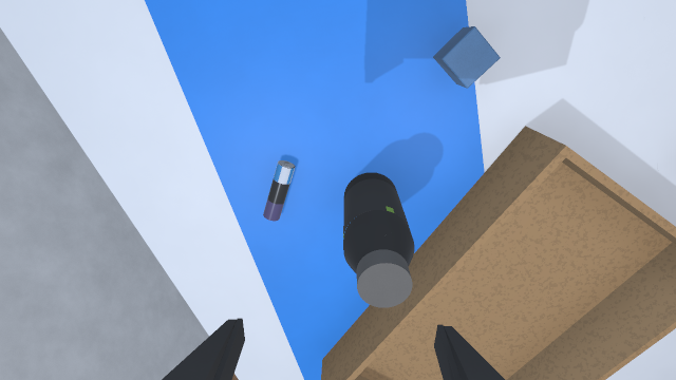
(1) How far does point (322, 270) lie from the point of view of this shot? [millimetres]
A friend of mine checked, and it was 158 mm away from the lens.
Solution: 158
